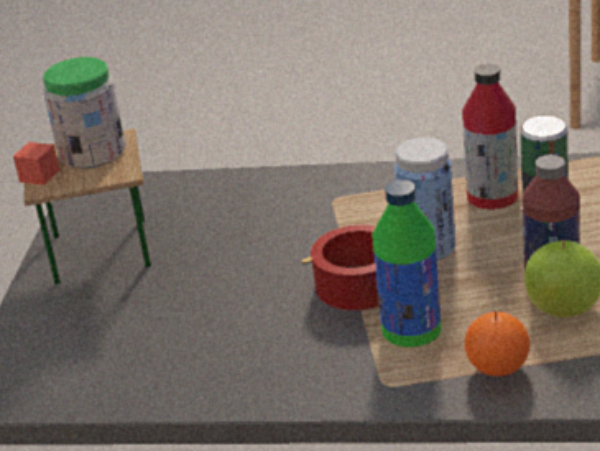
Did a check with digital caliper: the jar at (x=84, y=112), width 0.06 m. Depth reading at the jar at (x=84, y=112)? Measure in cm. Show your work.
Physical size ≈ 6.0 cm (as stated)
Edge pixels: (49, 120), (116, 105)
Size in the image = sqrt((116 - 49)^2 + (120 - 105)^2) = 69 px
Focal length ≈ 1330 px
Distance from the camera = focal length * physical size / size in the image = 1330 * 6.0 / 69 = 115.7 cm
